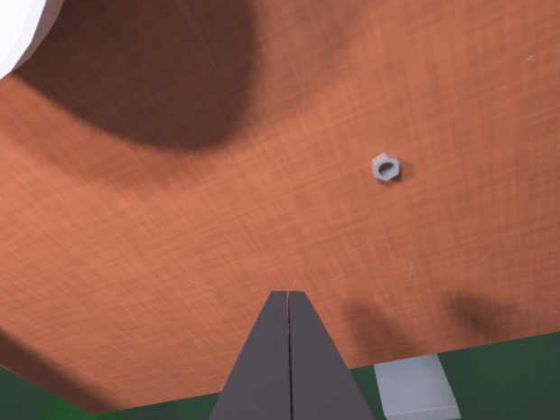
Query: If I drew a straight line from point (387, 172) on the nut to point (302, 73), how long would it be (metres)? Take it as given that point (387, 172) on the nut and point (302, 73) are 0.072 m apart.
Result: It's 0.072 m, as stated.
